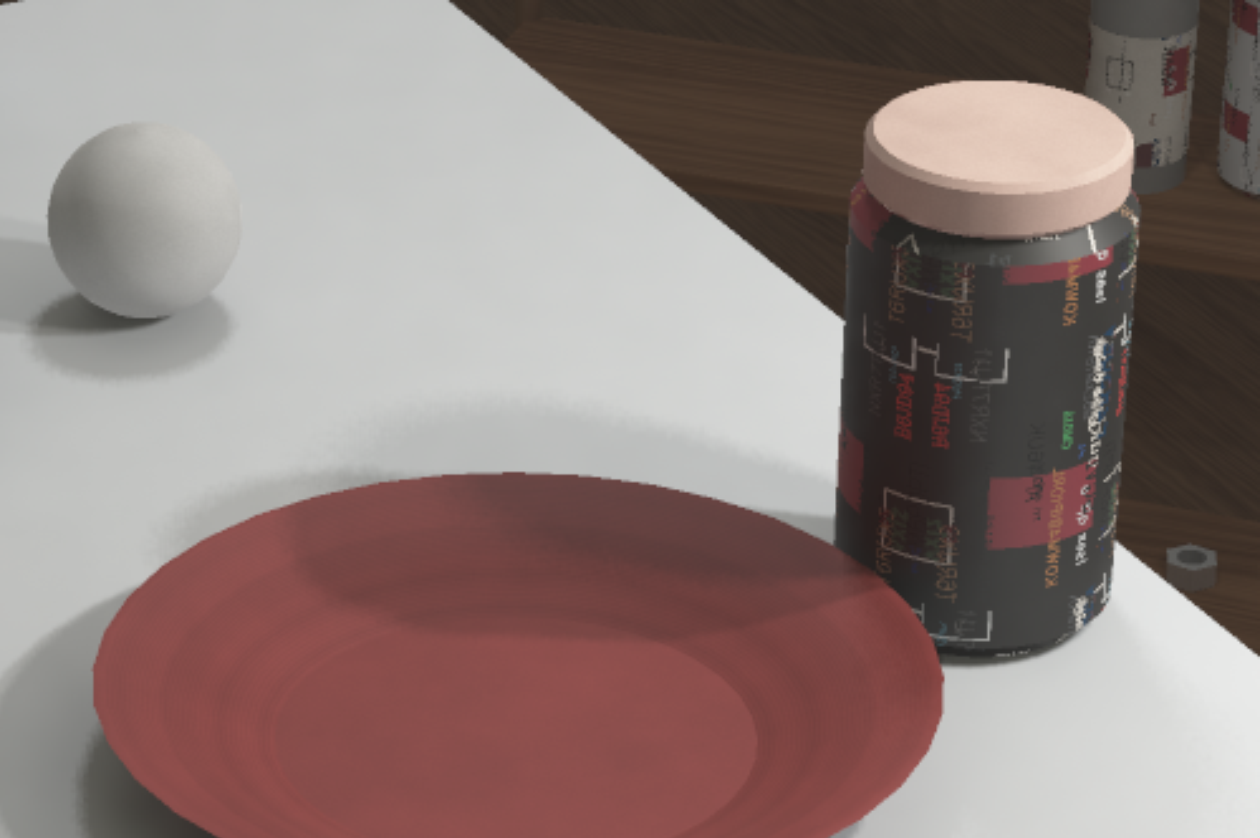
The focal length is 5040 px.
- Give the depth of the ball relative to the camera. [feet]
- 4.7 ft
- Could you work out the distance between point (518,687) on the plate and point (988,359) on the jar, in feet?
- 0.5 ft
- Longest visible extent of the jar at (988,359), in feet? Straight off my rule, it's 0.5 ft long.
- 0.5 ft
